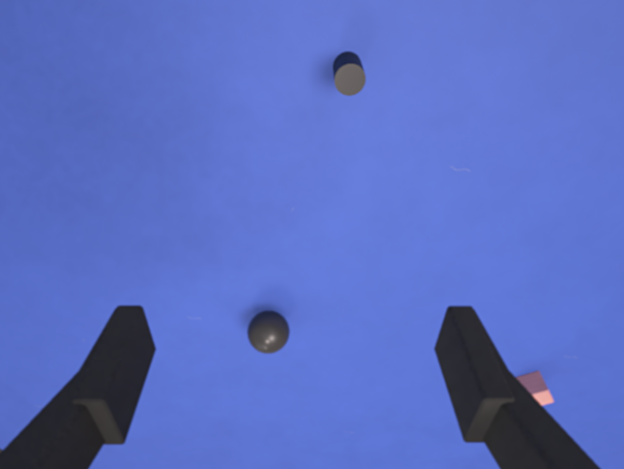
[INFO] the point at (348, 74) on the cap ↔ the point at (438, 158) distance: 10.1 cm
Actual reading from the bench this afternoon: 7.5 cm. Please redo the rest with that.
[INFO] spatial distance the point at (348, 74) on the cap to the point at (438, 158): 7.5 cm
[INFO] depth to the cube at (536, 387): 33.3 cm
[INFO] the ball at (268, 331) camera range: 27.6 cm
